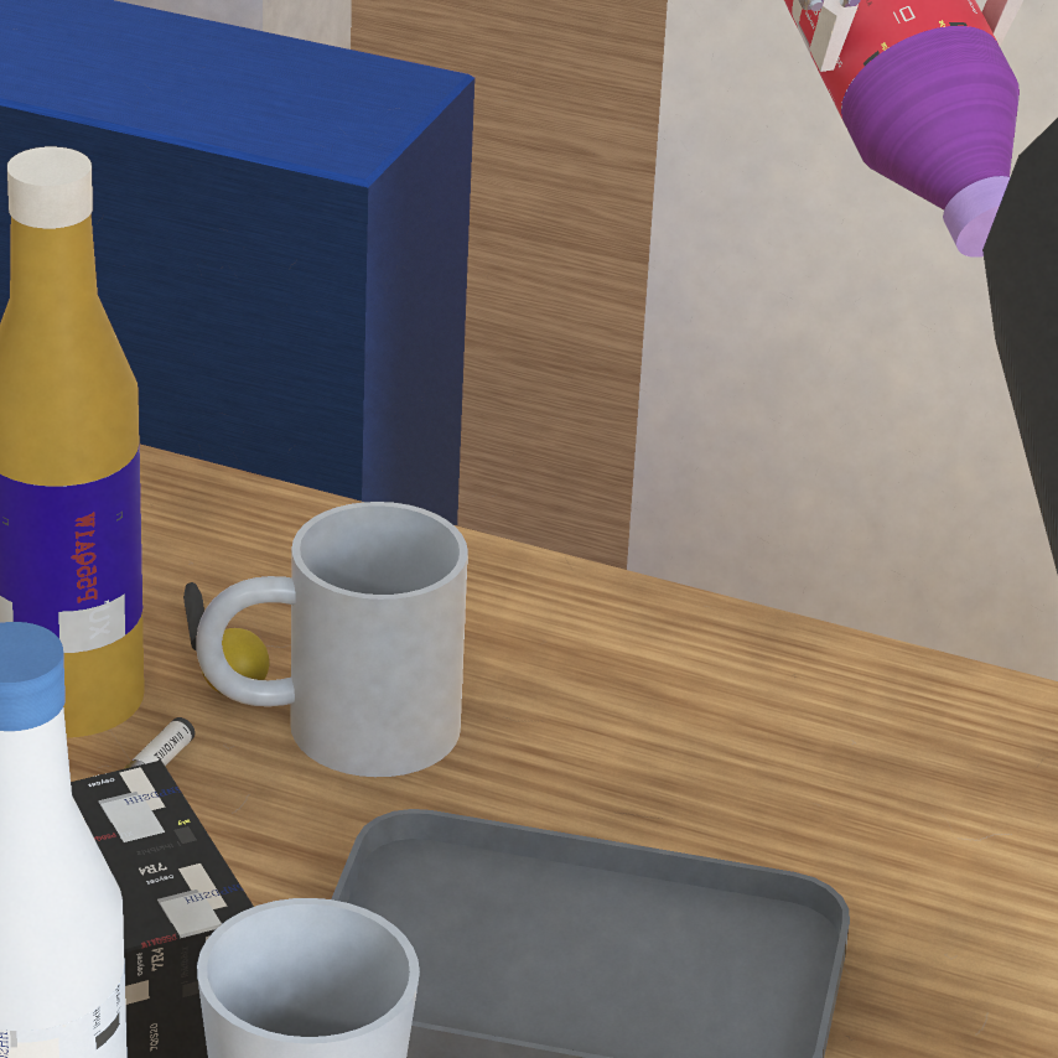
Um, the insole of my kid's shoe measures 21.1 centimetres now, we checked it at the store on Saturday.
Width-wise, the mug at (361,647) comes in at 10 centimetres.
